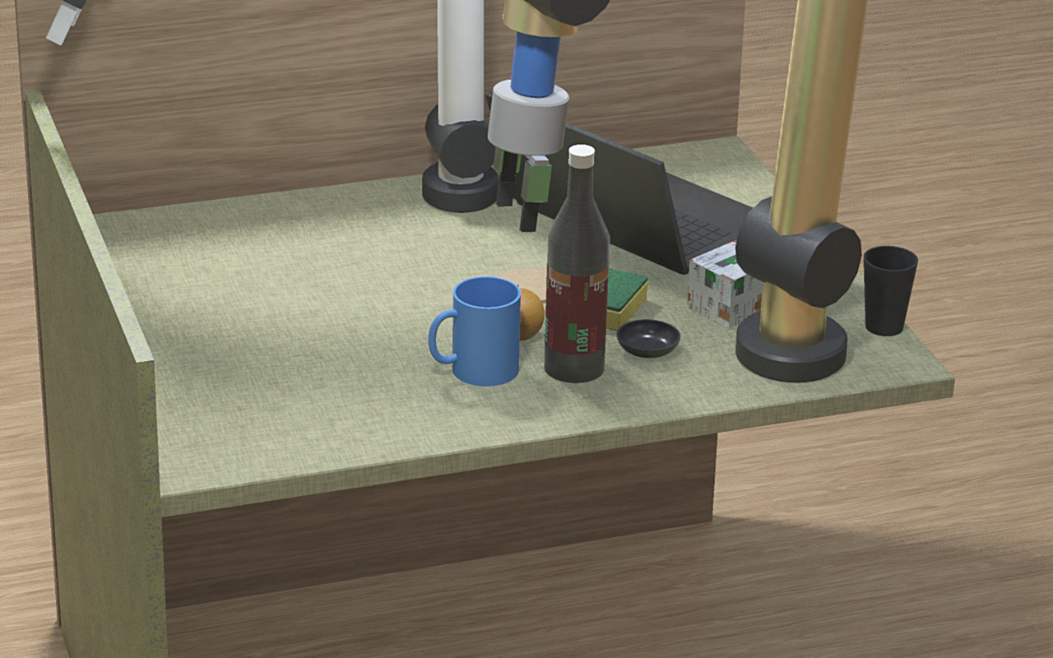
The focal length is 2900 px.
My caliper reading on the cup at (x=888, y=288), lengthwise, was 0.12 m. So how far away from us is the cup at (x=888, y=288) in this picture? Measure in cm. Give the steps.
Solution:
Physical size ≈ 12.0 cm (as stated)
Edges: (890, 246), (890, 335)
Size in the image = 335 − 246 = 89 px
Distance from the camera = focal length × physical size ÷ size in the image = 2900 × 12.0 ÷ 89 = 391.0 cm
